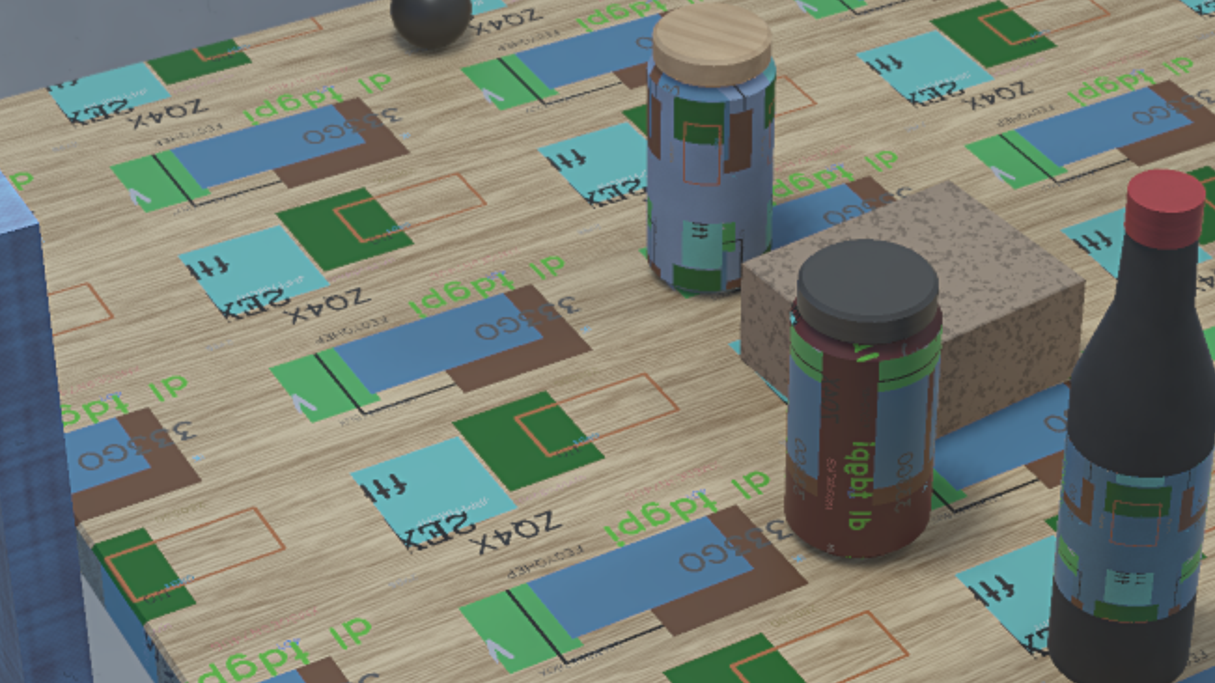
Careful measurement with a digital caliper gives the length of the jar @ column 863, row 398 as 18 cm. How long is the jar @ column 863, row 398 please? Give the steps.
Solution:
Actual size = 18.0 cm (from the question)
No estimate is needed, so the answer is 18.0 cm.
